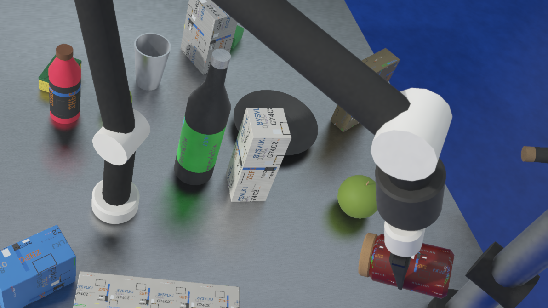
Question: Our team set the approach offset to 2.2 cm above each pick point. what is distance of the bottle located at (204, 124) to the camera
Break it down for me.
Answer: Physical size ≈ 7.3 cm
Opposite edges: (185, 112), (227, 121)
Size in the image = sqrt((227 - 185)^2 + (121 - 112)^2) = 43 px
Focal length ≈ 620 px
Depth = focal length * physical size / size in the image = 620 * 7.3 / 43 = 105.3 cm
